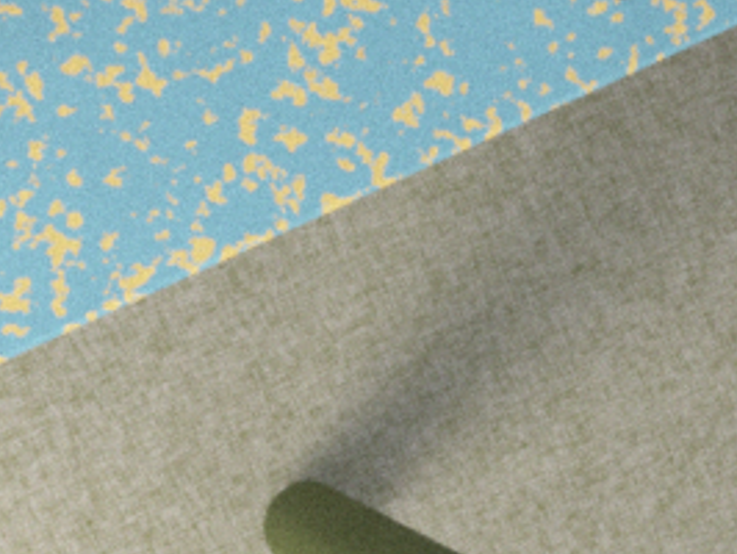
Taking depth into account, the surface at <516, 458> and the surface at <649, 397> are 15.7 cm apart.
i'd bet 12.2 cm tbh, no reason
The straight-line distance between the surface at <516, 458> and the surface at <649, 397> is 15.7 cm.
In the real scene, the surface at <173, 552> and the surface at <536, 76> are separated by 97.1 cm, point to point.
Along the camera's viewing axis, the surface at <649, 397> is 141.8 cm out.
